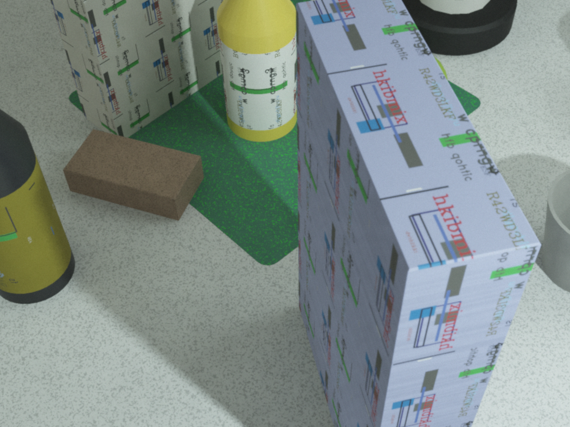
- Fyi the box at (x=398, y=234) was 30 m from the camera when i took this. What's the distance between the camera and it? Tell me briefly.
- It looks closer to 29.9 cm, so I'd double-check that 30 m.
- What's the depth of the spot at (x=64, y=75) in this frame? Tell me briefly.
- Maybe 80.9 cm.
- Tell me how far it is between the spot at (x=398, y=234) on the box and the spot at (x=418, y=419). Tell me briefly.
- I get 13.8 cm.
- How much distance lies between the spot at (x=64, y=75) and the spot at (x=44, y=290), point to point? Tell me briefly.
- 28.5 cm or so.
